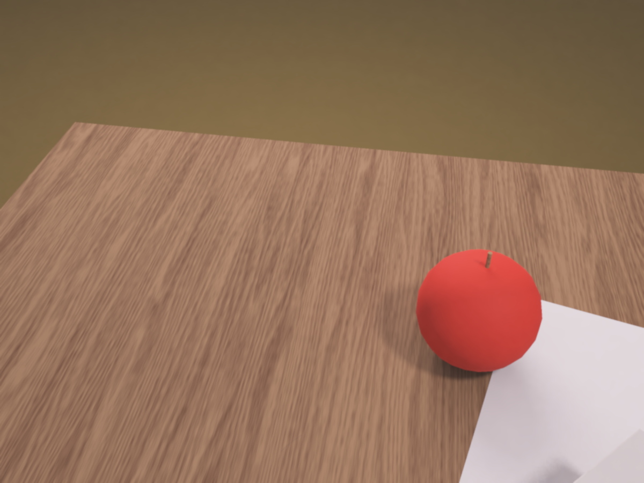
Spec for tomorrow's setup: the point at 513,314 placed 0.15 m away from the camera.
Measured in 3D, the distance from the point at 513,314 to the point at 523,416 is 0.061 m.
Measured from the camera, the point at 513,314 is 0.383 m away.
